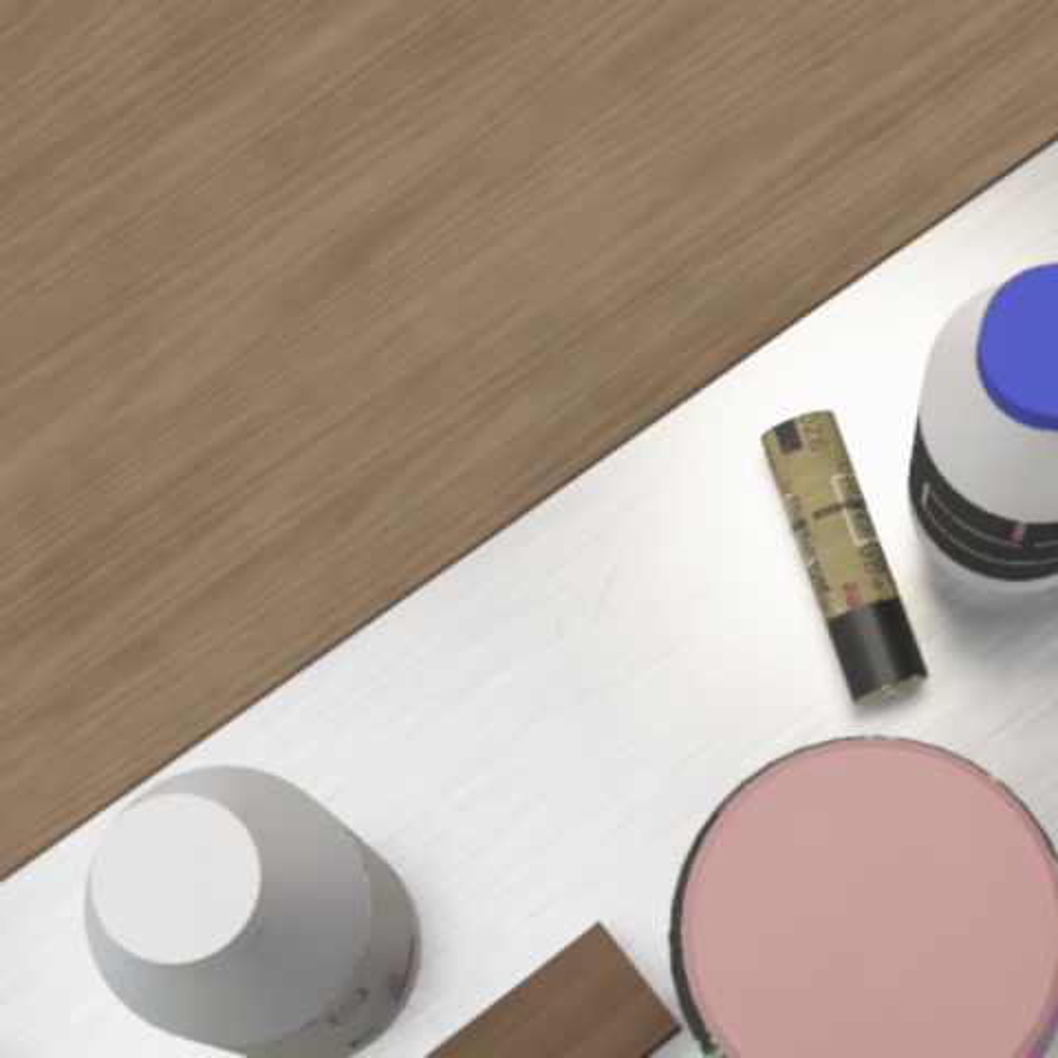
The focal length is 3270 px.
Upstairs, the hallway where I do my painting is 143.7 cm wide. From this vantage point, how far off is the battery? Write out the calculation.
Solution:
Real size ≈ 6.6 cm
Edge pixels: (795, 418), (893, 696)
Size in the image = sqrt((893 - 795)^2 + (696 - 418)^2) = 295 px
Distance from the camera = focal length * real size / size in the image = 3270 * 6.6 / 295 = 73.2 cm
